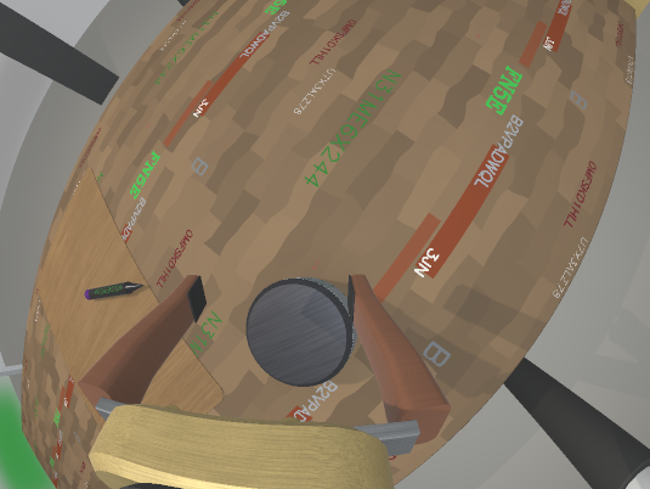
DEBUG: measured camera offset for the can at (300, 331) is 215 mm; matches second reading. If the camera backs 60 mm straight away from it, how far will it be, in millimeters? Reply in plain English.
That would be 275 mm.

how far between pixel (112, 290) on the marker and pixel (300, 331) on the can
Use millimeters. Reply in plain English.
The segment joining pixel (112, 290) on the marker and pixel (300, 331) on the can has a length of 263 mm.

